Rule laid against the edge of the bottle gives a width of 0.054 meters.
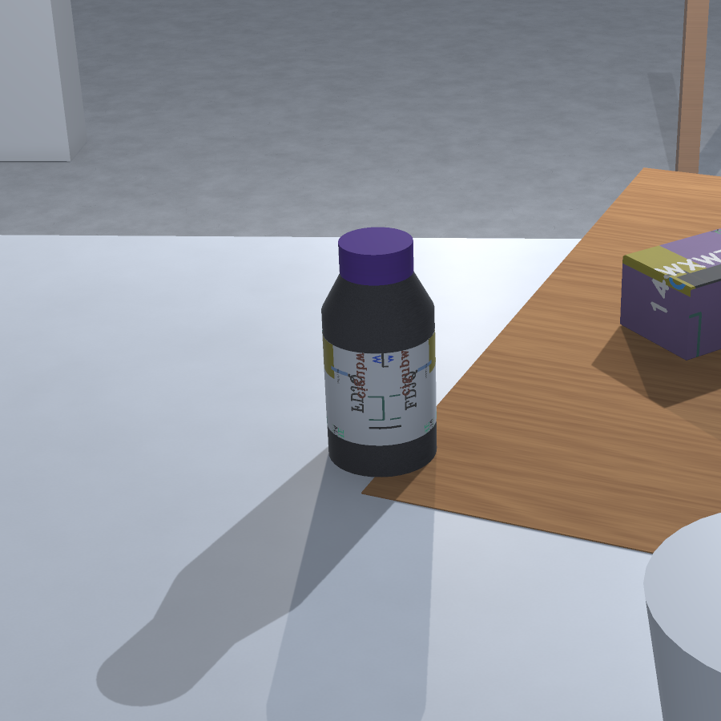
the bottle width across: 0.054 meters
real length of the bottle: 0.123 meters
